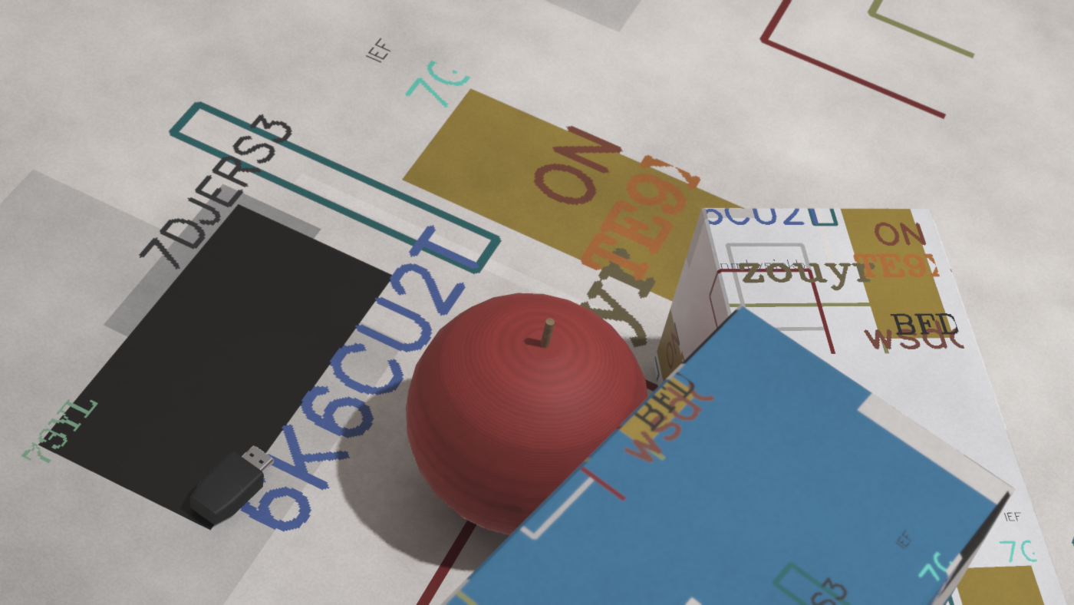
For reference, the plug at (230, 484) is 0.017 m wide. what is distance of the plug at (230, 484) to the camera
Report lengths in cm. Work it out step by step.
Physical span ≈ 1.7 cm (as stated)
Endpoints: (215, 466), (248, 500)
Apparent span = sqrt((248 - 215)^2 + (500 - 466)^2) = 47 px
Focal length ≈ 1900 px
Depth = focal length * physical span / apparent span = 1900 * 1.7 / 47 = 68.7 cm
